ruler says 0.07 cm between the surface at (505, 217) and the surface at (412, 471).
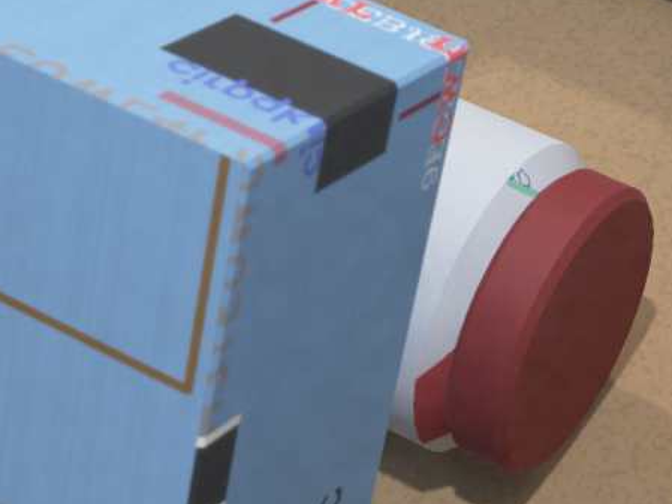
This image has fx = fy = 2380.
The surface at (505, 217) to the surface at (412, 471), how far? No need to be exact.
That 0.07 cm doesn't fit this picture. I'd estimate 0.07 m.

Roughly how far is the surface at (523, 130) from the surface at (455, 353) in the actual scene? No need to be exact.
0.05 m

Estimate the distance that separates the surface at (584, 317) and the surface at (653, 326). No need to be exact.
About 0.05 m, straight-line.

